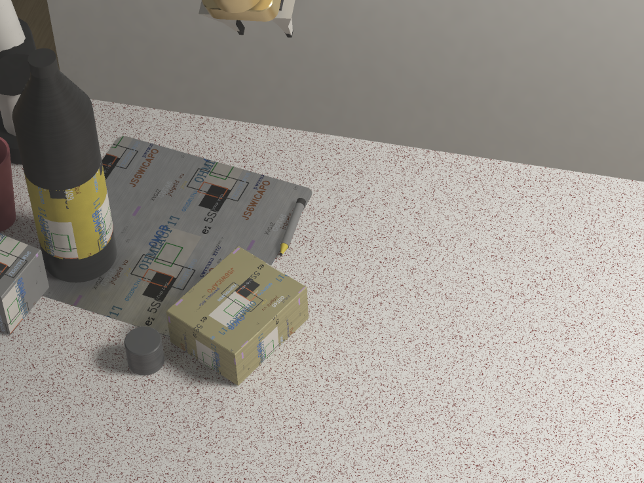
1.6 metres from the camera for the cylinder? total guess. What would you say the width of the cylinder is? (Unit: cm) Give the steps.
Distance ≈ 200.1 cm
Edge pixels: (126, 353), (162, 347)
Size in the image = sqrt((162 - 126)^2 + (353 - 347)^2) = 36 px
Focal length ≈ 1820 px
Physical size = distance * size in the image / focal length = 200.1 * 36 / 1820 = 4.0 cm
